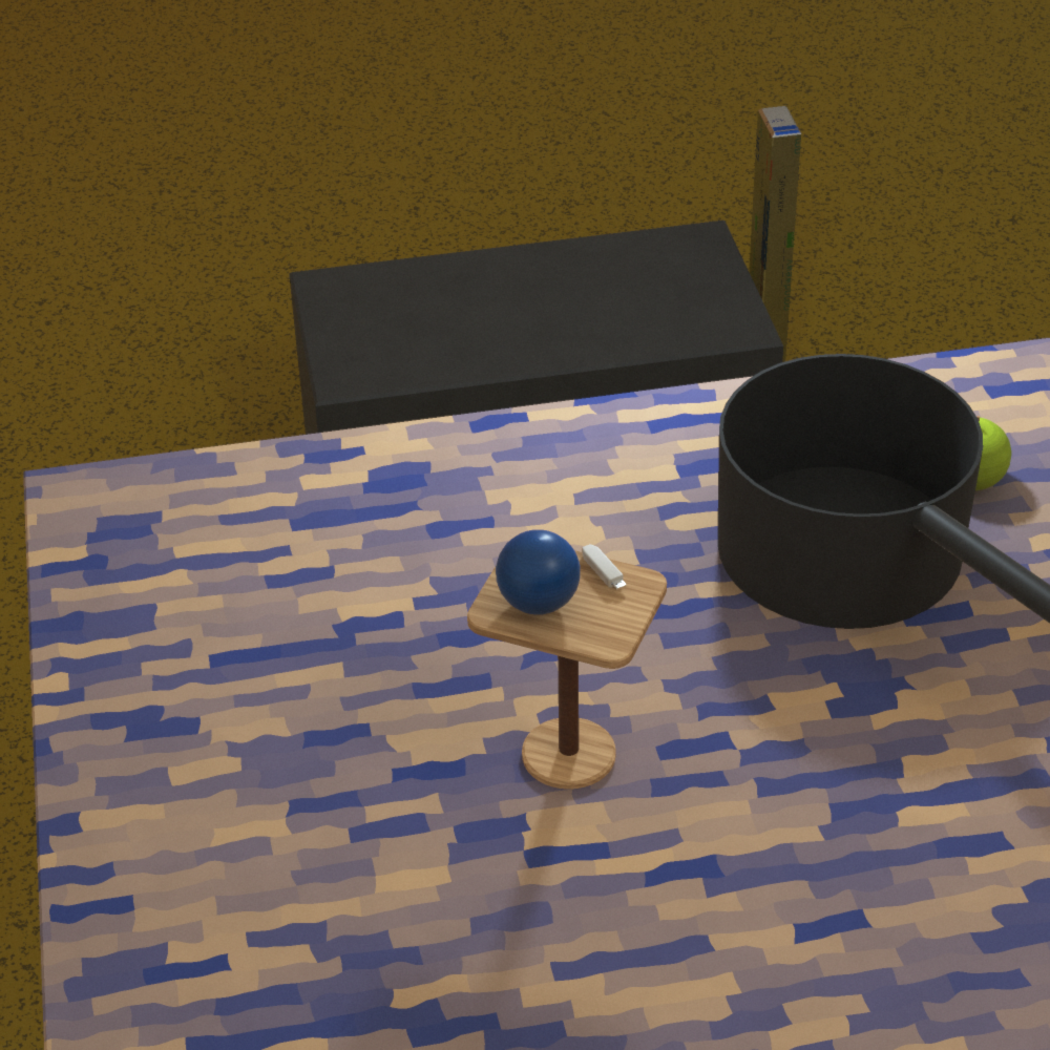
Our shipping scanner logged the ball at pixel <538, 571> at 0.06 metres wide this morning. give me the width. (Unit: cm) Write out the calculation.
Real span = 6.0 cm (as stated)
There's nothing to calculate: the width is 6.0 cm.
